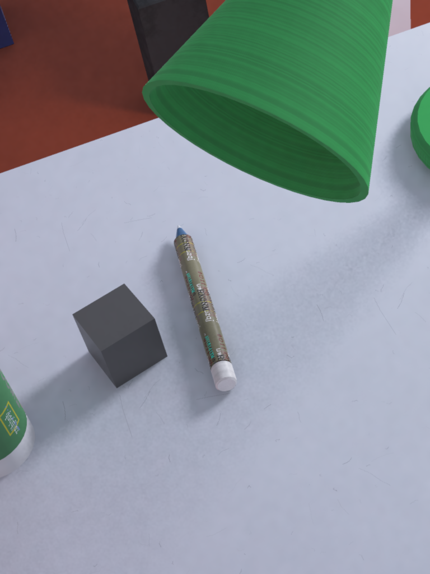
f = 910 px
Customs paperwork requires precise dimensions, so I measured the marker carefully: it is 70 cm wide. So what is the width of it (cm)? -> About 1.2 cm, going by the photo. Is 70 cm a typo?
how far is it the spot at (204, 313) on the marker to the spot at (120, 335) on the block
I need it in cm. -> about 5.9 cm
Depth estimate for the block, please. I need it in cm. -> about 52.3 cm
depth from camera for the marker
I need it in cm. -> about 55.5 cm
